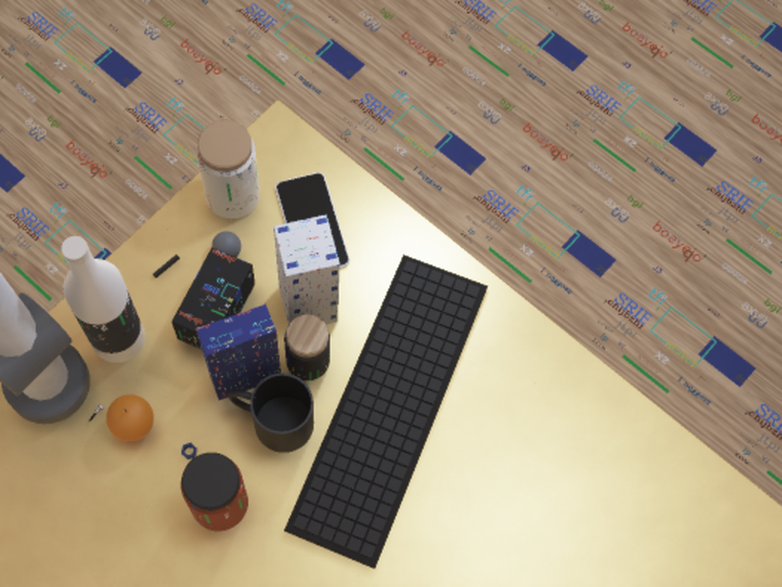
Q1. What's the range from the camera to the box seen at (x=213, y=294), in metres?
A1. Its depth is about 1.5 metres.

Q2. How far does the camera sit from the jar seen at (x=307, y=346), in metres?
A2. Depth: 1.5 metres.

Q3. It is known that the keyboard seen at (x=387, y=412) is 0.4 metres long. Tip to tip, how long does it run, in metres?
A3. It's 0.4 metres long.

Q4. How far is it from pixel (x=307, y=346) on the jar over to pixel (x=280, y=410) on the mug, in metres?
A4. Straight line: 0.1 metres.

